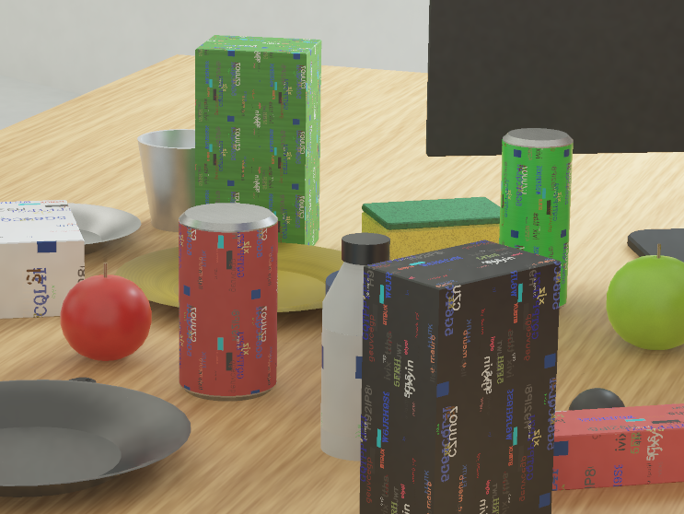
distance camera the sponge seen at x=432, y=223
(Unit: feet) 6.4
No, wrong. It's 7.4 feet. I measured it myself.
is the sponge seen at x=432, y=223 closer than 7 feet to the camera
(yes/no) no
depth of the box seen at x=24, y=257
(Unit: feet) 6.7
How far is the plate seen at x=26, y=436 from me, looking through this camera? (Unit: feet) 5.7
